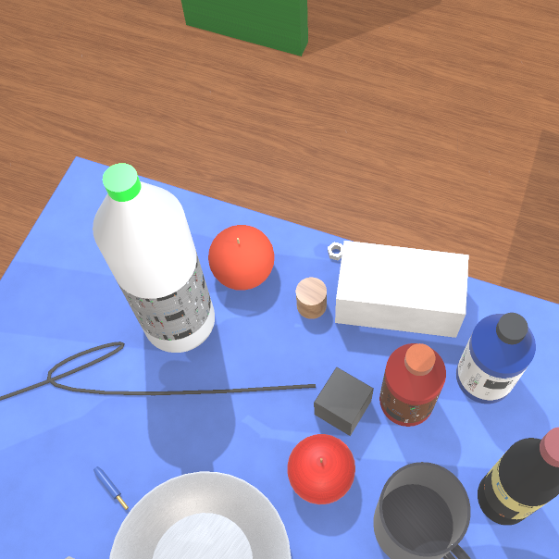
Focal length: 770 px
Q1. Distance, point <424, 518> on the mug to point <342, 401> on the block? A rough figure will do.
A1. 15 cm

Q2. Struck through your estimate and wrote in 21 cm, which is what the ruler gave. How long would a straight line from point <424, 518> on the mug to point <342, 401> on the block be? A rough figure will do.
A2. 21 cm

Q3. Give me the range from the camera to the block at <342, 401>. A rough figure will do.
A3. 116 cm

